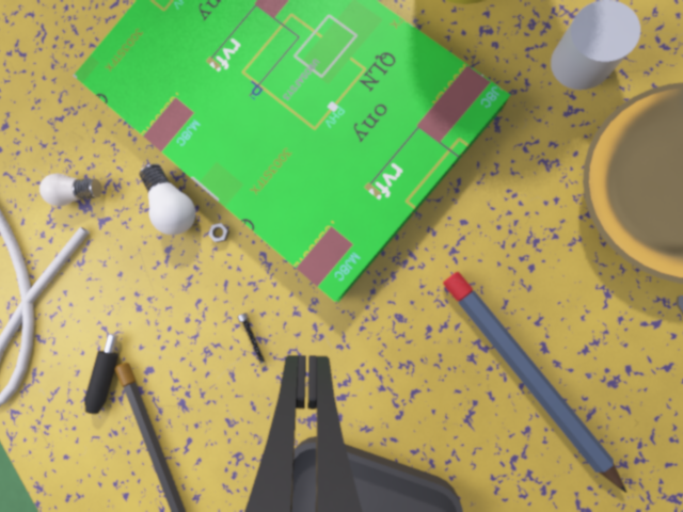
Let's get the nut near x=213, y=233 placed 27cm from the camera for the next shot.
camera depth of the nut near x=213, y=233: 29cm
